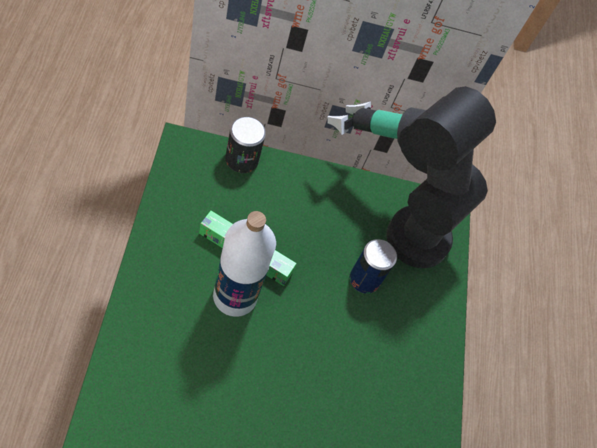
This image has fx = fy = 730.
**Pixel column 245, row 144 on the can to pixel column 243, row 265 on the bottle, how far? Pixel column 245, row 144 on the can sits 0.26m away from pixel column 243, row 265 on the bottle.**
0.26m

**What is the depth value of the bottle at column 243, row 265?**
~0.9m

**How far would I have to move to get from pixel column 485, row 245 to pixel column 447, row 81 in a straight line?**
~0.55m

